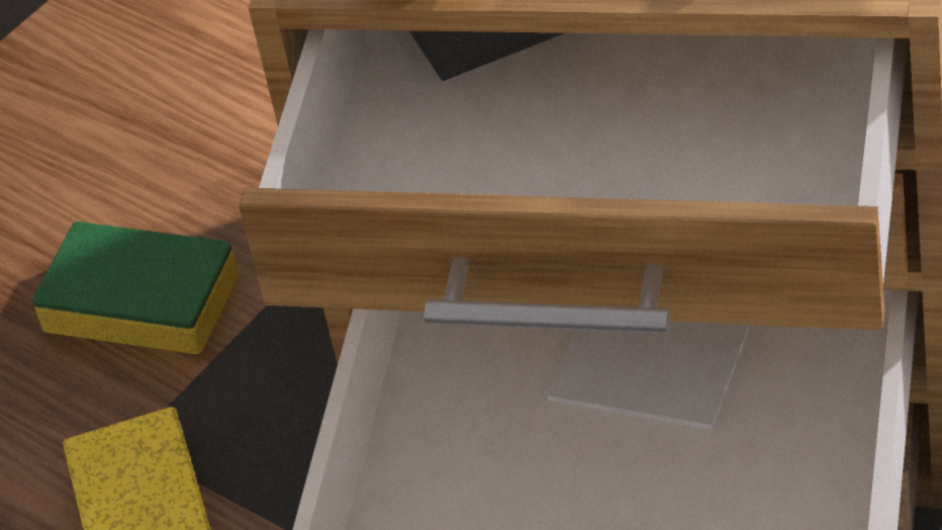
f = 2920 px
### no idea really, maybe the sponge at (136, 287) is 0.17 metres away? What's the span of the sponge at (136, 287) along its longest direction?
Estimated 0.11 metres.

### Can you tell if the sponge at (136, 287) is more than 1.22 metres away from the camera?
Yes

